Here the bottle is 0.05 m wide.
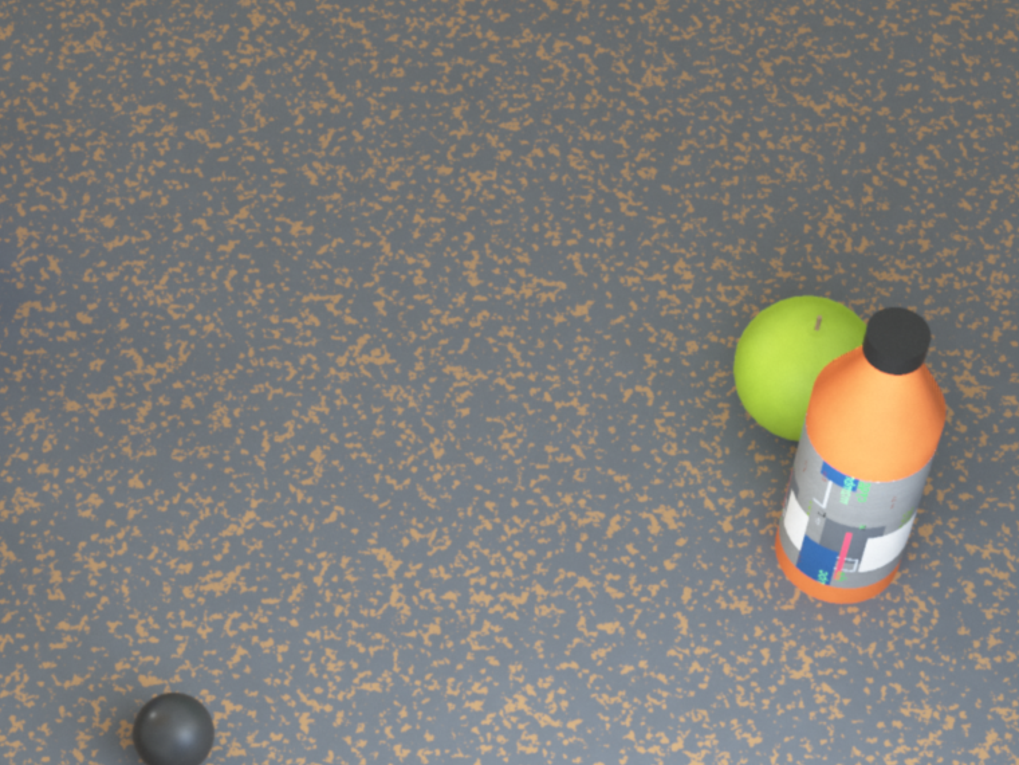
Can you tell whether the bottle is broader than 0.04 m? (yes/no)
Yes

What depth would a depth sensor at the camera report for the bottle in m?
1.07 m

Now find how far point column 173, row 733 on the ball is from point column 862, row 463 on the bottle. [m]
0.28 m

